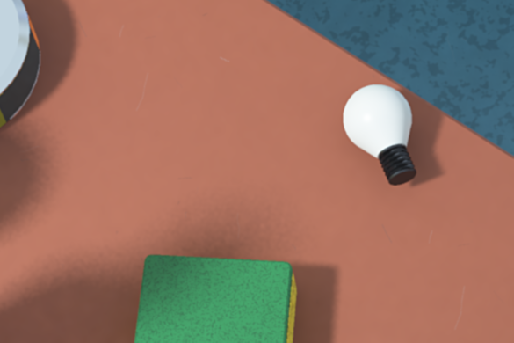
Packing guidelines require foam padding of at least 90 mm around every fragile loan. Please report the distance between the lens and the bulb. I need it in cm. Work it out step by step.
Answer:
Actual span ≈ 3.7 cm
Endpoints: (355, 93), (409, 154)
Apparent span = √((409 - 355)² + (154 - 93)²) = 81 px
Focal length ≈ 1960 px
Distance = focal length · actual span / apparent span = 1960 · 3.7 / 81 = 89.5 cm
